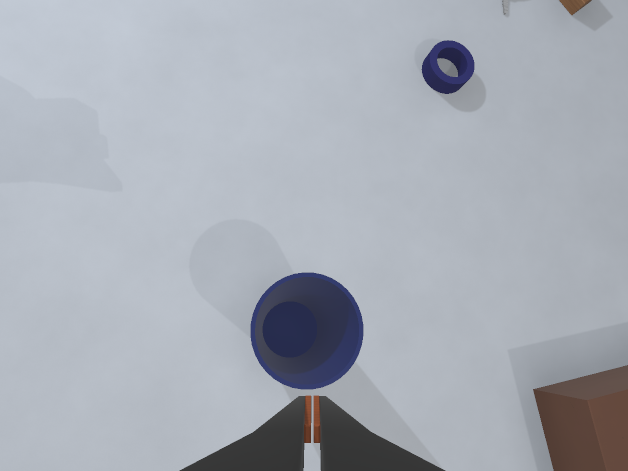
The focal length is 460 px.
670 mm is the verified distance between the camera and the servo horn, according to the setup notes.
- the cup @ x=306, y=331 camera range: 384 mm
